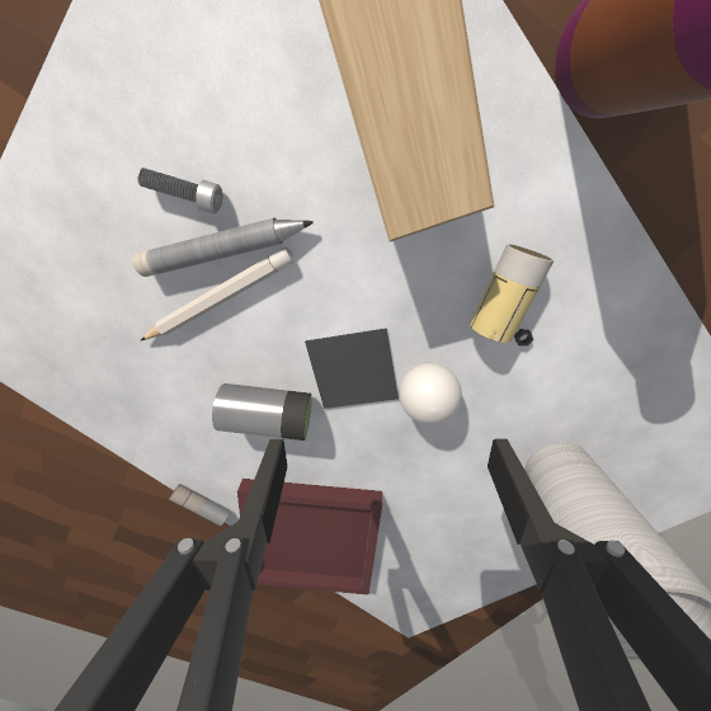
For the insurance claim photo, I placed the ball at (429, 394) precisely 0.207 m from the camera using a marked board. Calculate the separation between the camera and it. 0.207 m.
